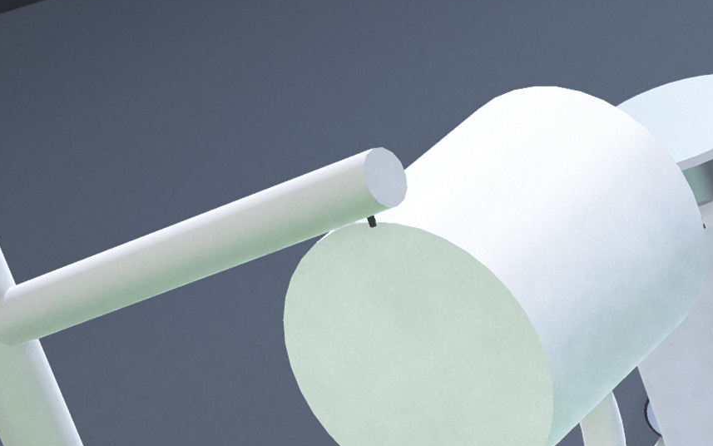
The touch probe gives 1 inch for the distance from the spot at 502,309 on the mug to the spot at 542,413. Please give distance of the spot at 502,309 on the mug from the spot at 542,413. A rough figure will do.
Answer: 1 inch.
